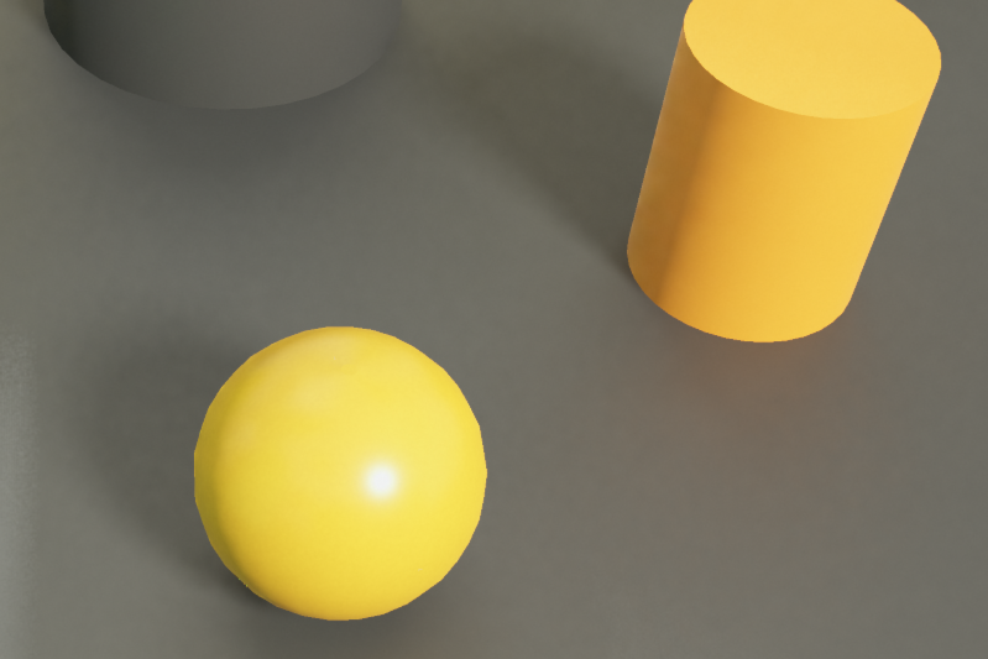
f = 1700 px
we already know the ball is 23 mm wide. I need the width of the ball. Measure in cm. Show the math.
Real size = 2.3 cm (as stated)
There's nothing to calculate: the width is 2.3 cm.
